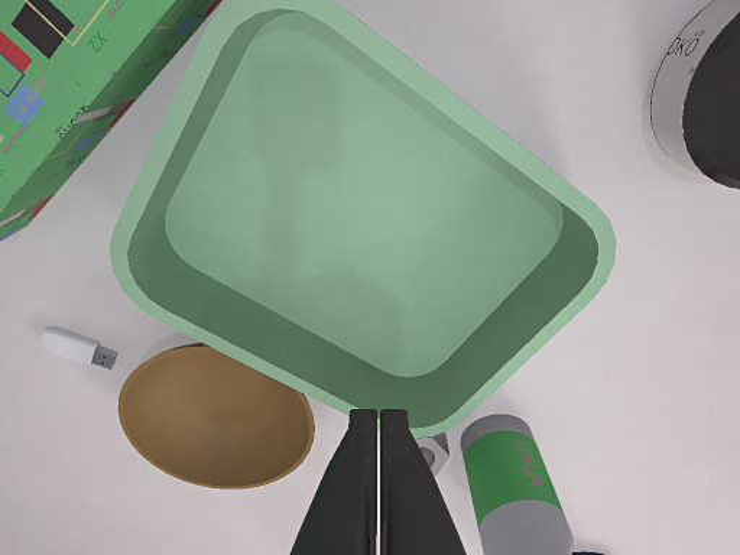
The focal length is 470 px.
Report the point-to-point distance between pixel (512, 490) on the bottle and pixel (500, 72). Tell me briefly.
My estimate is 226 millimetres.
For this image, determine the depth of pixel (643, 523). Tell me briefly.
Looks like 377 millimetres.
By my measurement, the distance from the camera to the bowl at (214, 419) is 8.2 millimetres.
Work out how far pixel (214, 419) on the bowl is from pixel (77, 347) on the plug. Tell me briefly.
97 millimetres
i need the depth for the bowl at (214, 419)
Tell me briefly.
About 318 millimetres, going by the photo. Is 8.2 millimetres a typo?
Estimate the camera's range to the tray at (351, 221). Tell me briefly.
251 millimetres from the camera.
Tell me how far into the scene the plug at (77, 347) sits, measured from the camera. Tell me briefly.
About 285 millimetres from the camera.
